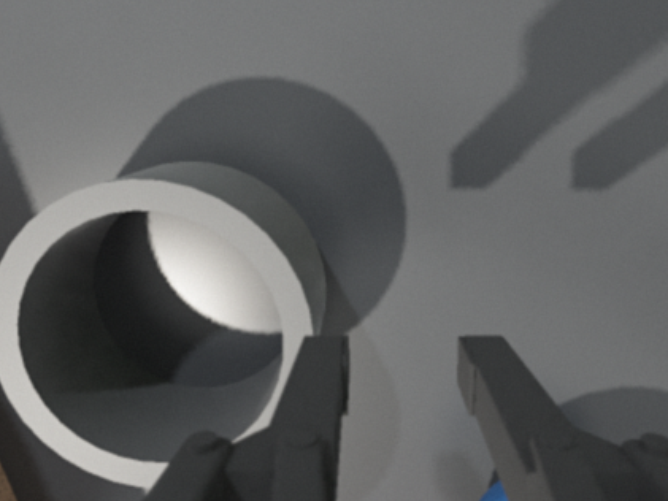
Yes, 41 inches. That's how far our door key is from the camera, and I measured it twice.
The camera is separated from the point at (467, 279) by 8 inches.
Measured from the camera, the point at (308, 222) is 8 inches away.
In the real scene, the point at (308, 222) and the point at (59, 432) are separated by 4 inches, point to point.
